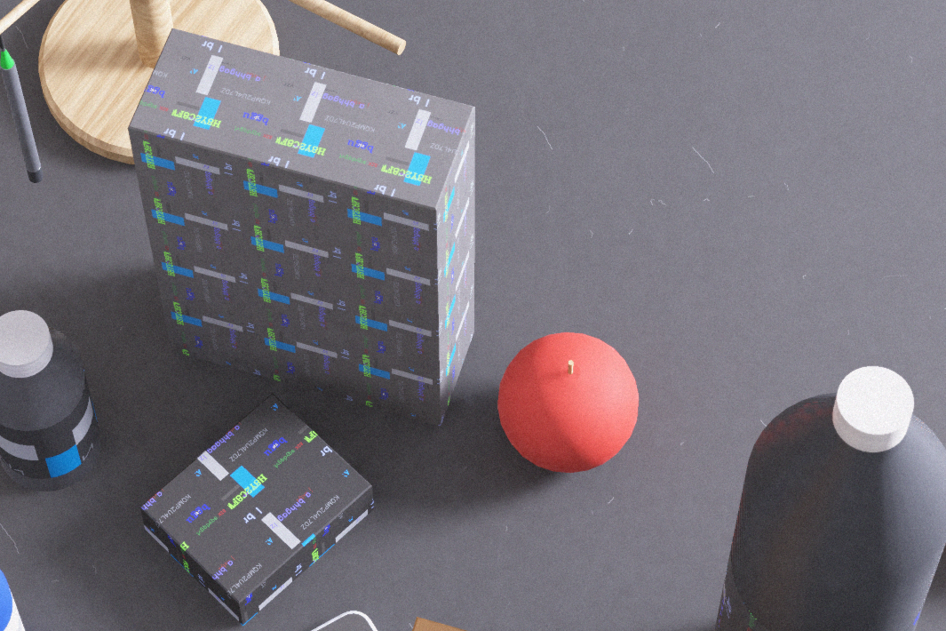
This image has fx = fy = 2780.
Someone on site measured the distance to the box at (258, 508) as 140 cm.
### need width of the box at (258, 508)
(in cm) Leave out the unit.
9.5

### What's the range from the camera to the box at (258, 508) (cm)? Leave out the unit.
140

